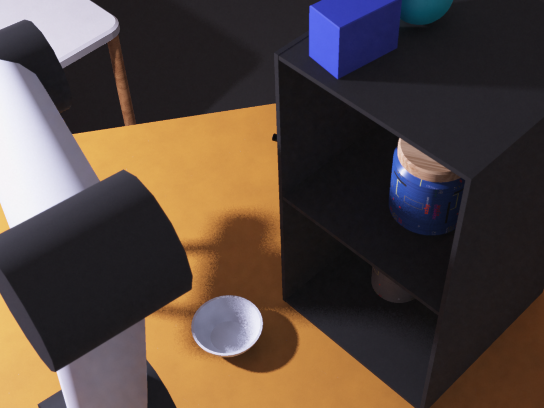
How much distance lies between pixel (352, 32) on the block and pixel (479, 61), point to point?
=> 13.3 centimeters
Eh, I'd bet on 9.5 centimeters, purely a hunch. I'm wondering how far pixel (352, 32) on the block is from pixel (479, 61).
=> 13.3 centimeters
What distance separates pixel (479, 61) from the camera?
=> 83.3 centimeters
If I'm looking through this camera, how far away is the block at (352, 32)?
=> 79.2 centimeters
